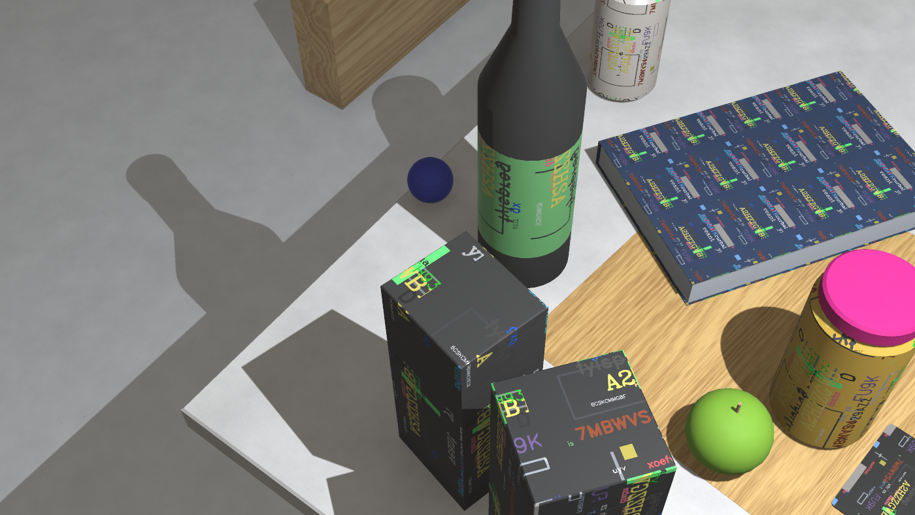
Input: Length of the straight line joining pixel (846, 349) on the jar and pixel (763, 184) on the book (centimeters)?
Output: around 24.7 cm
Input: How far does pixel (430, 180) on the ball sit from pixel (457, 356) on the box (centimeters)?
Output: around 31.4 cm
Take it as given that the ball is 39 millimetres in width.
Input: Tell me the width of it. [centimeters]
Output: 3.9 cm
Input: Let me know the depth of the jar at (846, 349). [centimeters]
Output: around 65.5 cm
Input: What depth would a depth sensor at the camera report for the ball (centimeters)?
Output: around 87.5 cm
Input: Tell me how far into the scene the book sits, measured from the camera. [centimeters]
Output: around 87.3 cm
